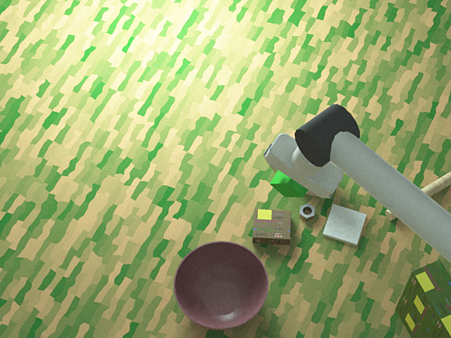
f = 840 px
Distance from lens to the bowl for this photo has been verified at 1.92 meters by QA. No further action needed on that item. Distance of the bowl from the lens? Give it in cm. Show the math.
Depth ≈ 192.0 cm (given)
Answer: 192.0 cm
